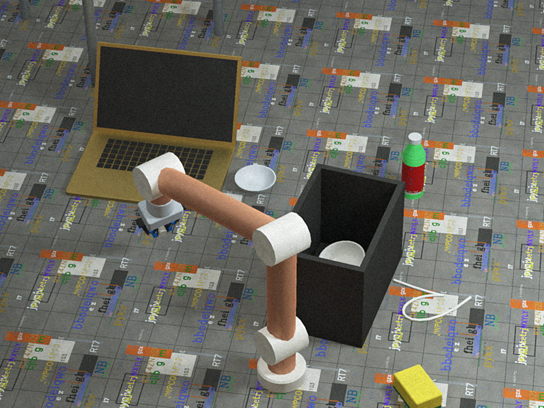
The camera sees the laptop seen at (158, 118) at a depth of 3.82 m.
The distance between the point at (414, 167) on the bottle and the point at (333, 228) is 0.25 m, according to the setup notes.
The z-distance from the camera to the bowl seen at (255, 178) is 3.71 m.
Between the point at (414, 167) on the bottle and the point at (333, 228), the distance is 0.25 m.
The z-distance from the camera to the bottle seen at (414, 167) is 3.58 m.
